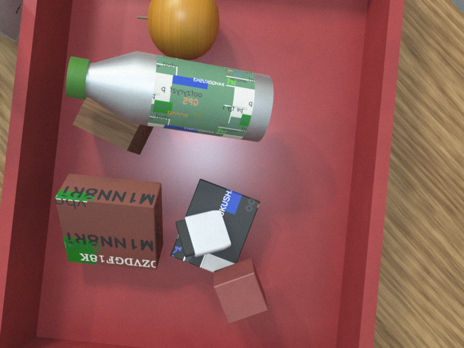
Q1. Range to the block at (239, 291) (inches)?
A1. 14.6

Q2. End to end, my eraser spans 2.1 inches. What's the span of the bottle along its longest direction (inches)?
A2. 5.9

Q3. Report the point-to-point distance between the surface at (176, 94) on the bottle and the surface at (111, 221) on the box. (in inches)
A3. 4.7

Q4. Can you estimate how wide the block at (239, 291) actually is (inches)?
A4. 1.4

